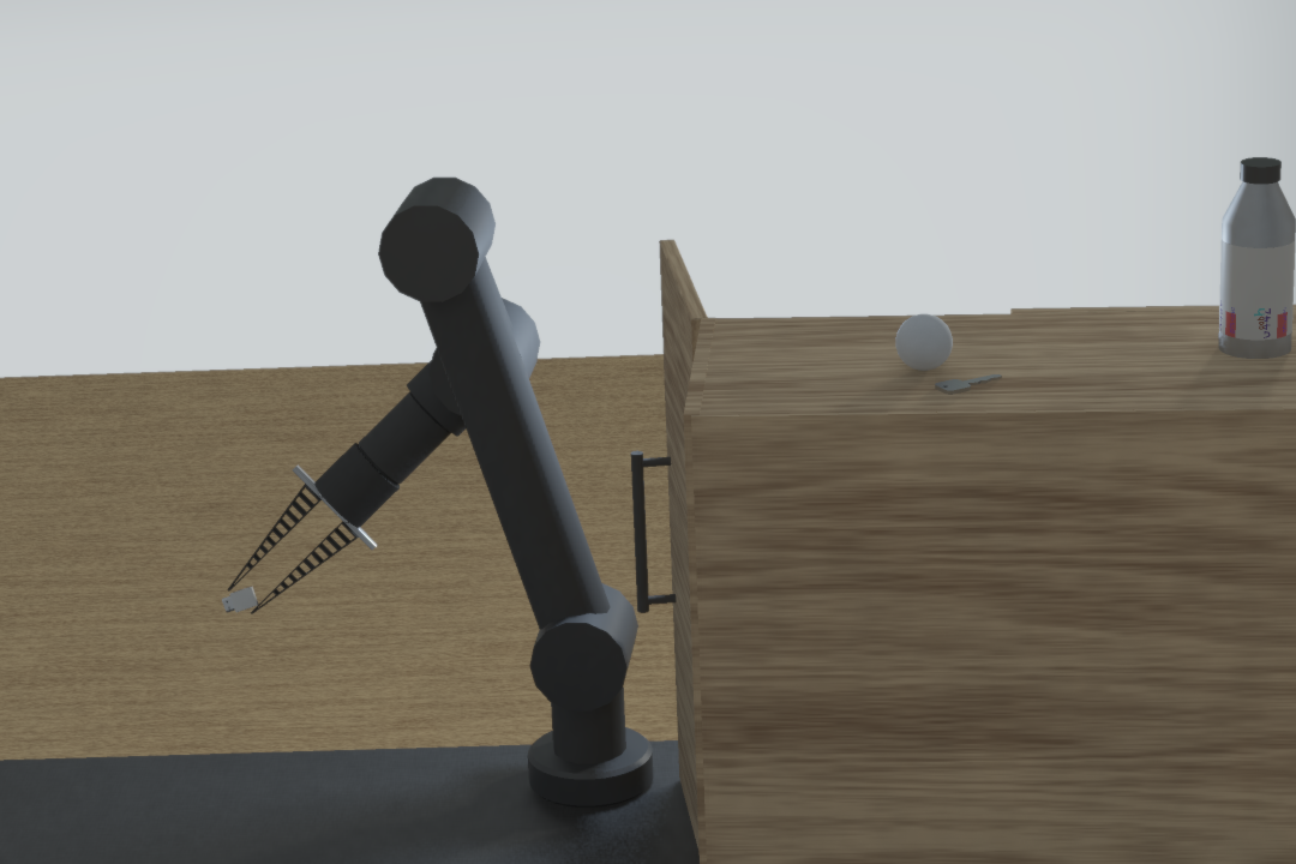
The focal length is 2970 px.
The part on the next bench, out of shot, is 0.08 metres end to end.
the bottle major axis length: 0.15 metres
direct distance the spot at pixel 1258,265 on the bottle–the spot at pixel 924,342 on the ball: 0.25 metres
